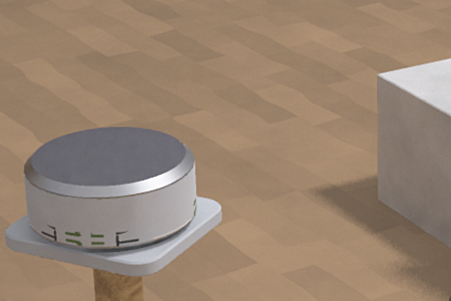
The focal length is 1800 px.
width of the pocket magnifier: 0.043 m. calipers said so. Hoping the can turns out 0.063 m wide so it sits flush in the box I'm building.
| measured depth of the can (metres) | 0.857 |
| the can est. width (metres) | 0.084 |
